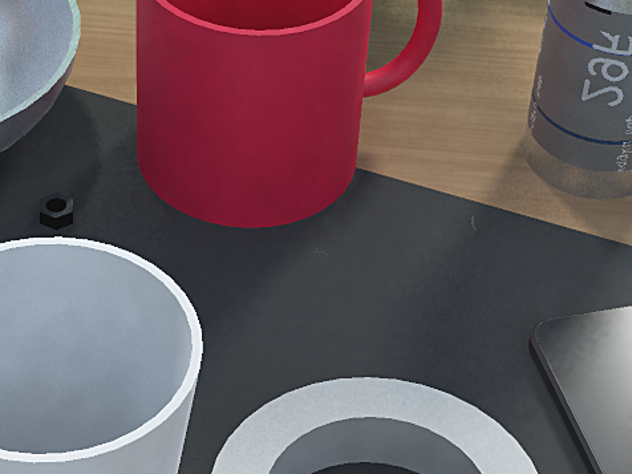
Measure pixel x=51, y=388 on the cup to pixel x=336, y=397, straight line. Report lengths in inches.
4.1 inches.

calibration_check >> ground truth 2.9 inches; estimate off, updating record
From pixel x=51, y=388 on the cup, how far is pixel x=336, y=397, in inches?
2.9 inches.

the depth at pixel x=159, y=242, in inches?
21.6 inches.

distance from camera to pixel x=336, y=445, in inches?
19.2 inches.

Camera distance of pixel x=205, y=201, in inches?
21.7 inches.

